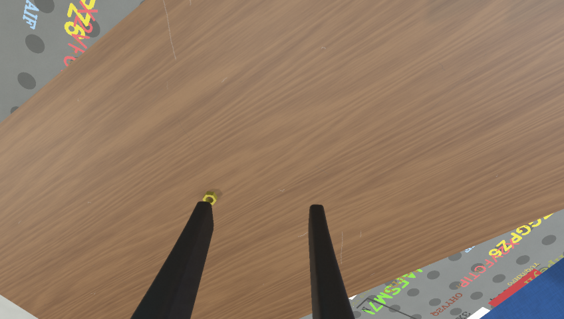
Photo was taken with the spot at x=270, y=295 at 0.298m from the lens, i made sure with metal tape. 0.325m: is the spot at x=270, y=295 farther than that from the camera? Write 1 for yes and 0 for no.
0
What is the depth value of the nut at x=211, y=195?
0.24m
